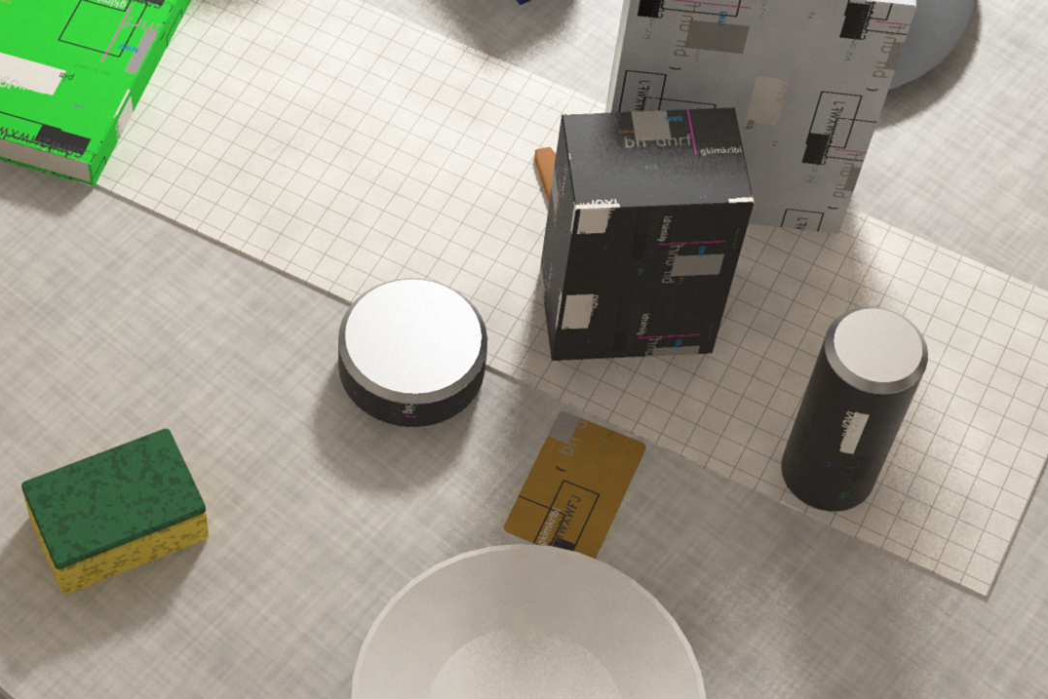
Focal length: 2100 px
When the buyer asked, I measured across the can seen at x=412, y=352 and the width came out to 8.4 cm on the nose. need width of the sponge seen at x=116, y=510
around 8.8 cm

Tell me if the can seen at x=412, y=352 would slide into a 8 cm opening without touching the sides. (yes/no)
no

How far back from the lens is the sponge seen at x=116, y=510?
around 113.6 cm

